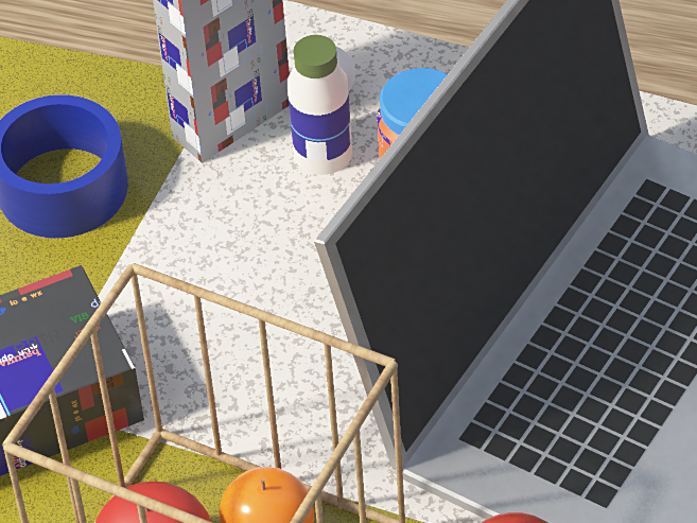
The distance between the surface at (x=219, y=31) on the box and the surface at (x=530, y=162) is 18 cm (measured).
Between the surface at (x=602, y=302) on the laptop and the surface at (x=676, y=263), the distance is 5 cm.
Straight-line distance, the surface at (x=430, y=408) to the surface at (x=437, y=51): 26 cm.
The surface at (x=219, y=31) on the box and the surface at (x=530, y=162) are 18 cm apart.
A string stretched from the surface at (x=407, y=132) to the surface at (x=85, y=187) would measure 23 cm.
